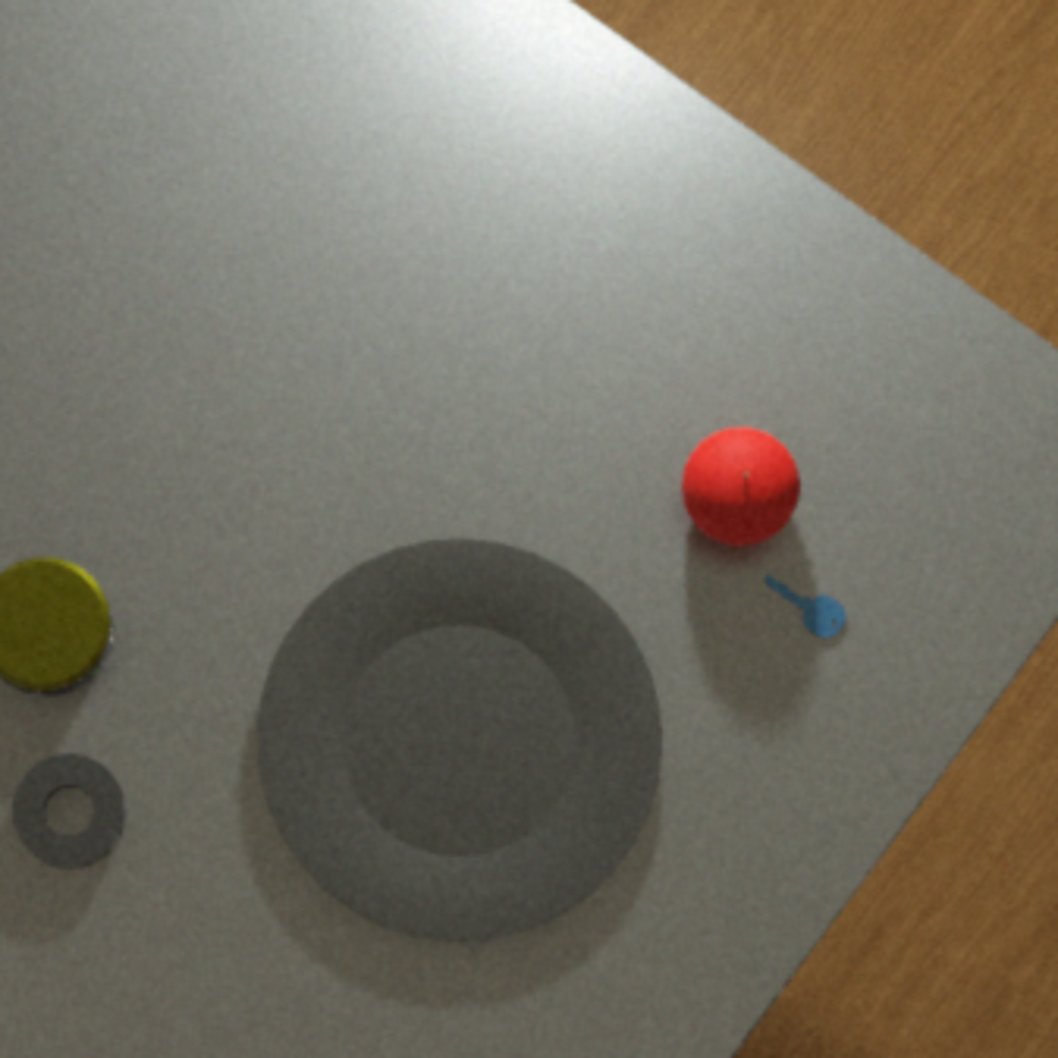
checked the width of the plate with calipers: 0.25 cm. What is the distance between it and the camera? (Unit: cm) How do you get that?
0.25 cm can't be right, so I'll go by the picture.
True size ≈ 25.1 cm
Edges: (259, 739), (660, 739)
Size in pixels = 660 - 259 = 401 px
Focal length ≈ 4130 px
Depth = focal length × true size / size in pixels = 4130 × 25.1 / 401 = 258.5 cm
